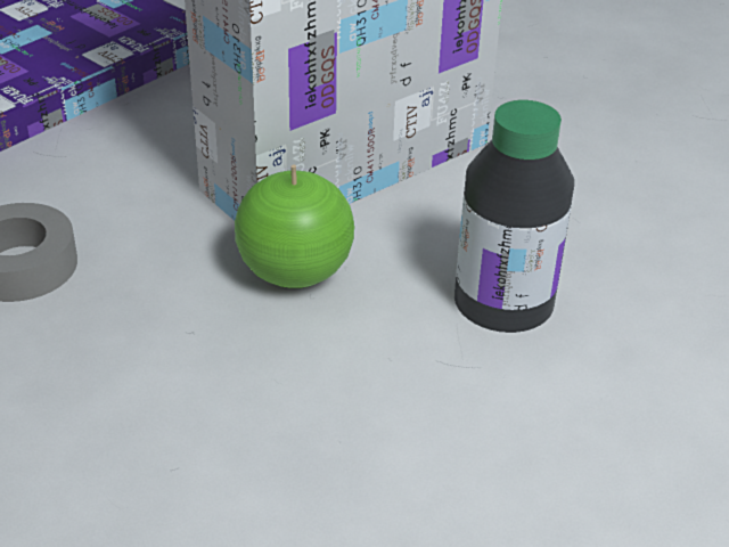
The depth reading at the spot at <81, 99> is 0.718 m.
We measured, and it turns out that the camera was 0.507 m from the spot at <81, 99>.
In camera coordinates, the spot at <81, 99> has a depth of 0.507 m.
